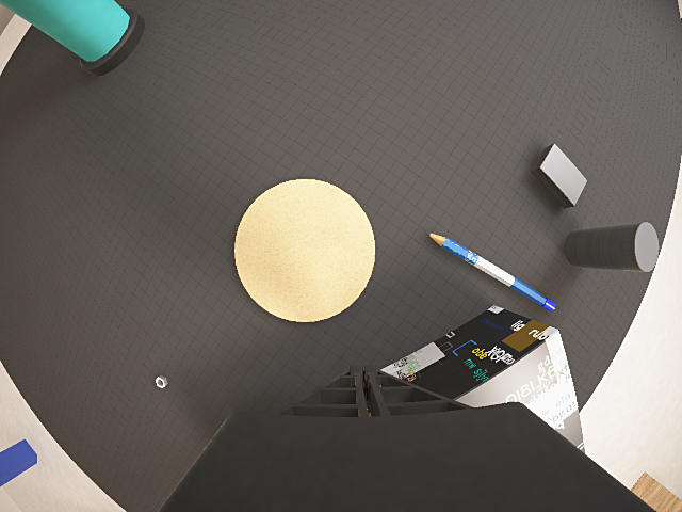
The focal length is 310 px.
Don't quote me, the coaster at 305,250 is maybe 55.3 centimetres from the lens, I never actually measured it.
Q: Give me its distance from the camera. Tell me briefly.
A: Somewhere near 21.6 centimetres.
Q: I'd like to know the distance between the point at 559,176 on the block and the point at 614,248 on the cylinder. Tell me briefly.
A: Looks like 7.5 centimetres.
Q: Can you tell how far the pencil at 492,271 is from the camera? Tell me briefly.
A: Somewhere near 20.7 centimetres.
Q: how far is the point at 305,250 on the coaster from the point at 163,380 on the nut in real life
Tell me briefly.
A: About 17.2 centimetres apart.
